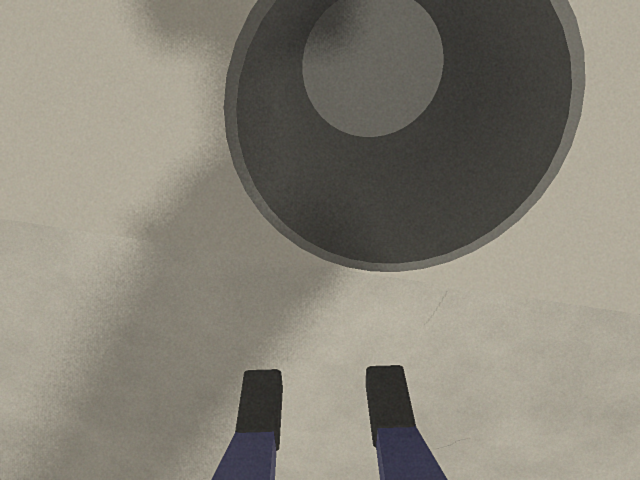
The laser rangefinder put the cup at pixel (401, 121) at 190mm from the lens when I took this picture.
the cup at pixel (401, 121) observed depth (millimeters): 190
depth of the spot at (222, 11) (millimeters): 173
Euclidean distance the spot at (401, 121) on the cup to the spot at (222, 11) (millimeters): 82
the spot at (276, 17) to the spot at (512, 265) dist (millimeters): 175
